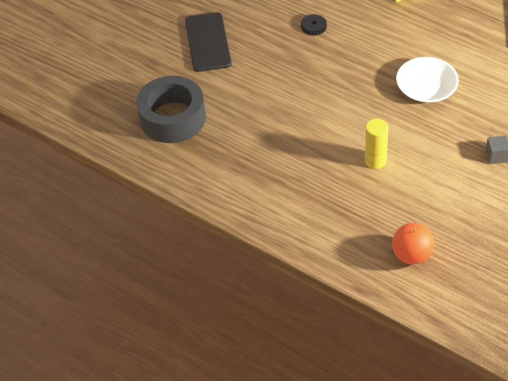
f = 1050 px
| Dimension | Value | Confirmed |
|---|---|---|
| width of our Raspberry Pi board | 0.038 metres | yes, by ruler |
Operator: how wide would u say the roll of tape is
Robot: 0.11 metres
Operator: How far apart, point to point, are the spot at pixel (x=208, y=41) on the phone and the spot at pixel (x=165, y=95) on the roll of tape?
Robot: 0.16 metres
